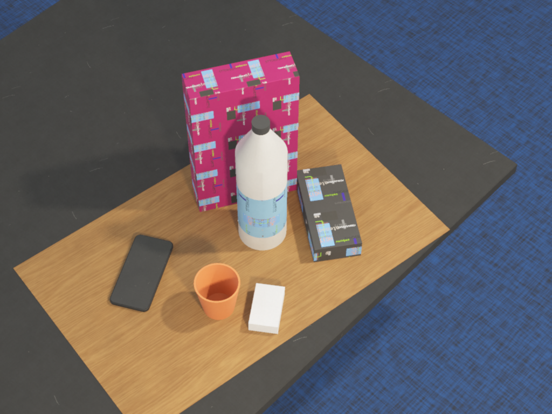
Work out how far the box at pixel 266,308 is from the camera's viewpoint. 6.6 ft
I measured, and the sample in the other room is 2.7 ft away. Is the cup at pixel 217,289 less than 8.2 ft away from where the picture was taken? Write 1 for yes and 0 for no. 1
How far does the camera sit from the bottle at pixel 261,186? 6.4 ft
